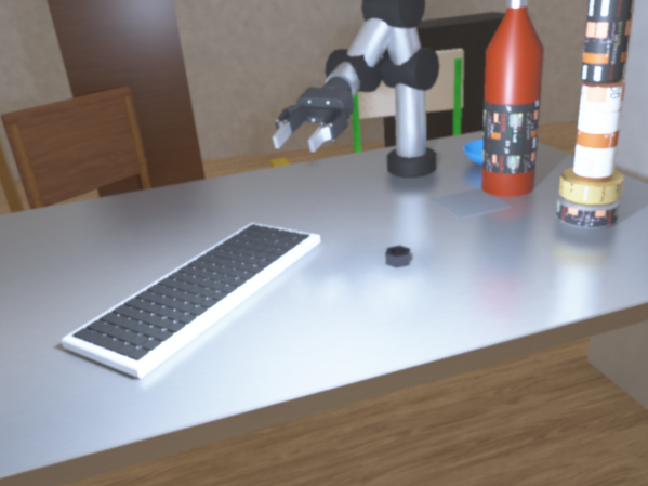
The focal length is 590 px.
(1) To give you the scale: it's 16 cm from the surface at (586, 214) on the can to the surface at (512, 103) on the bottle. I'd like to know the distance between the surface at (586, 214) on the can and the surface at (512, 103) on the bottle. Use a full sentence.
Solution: In the real scene, the surface at (586, 214) on the can and the surface at (512, 103) on the bottle are separated by 16 cm, point to point.
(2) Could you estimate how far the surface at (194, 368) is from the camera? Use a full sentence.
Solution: The distance between the lens and the surface at (194, 368) is 47 cm.
